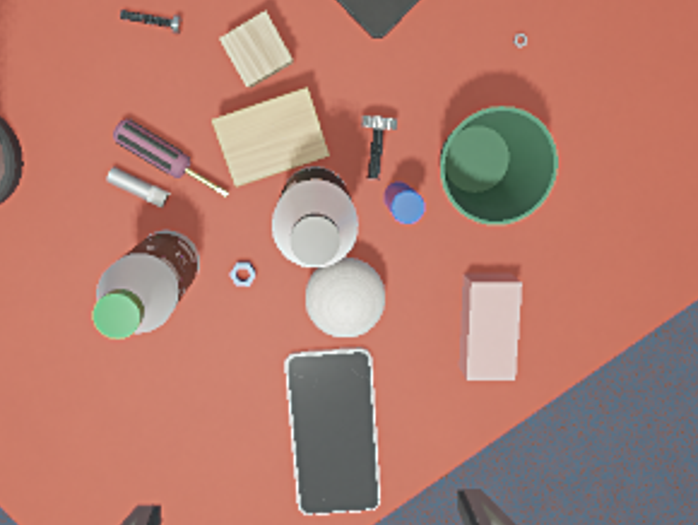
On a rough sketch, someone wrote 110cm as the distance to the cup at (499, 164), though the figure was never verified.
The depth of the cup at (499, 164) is 59.8cm.
